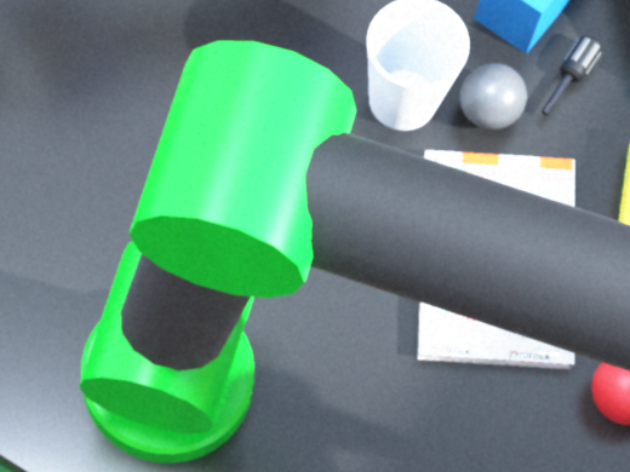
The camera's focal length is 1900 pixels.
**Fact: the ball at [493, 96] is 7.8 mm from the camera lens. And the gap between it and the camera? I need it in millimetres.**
About 1642 mm, going by the photo. Is 7.8 mm a typo?

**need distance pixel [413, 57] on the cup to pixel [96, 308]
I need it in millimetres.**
I get 355 mm.

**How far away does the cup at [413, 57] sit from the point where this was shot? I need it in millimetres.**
1681 mm or so.

